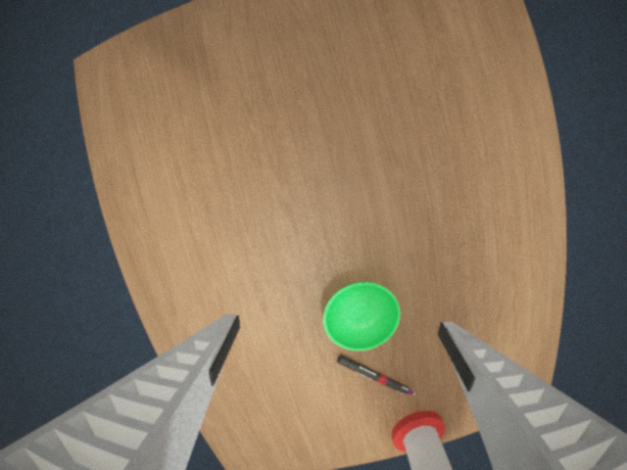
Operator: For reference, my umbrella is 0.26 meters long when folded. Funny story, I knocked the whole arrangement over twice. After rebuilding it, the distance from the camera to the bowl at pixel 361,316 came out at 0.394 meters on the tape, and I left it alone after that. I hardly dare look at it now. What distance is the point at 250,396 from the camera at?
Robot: approx. 0.429 meters
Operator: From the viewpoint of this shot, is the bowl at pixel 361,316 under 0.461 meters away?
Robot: yep
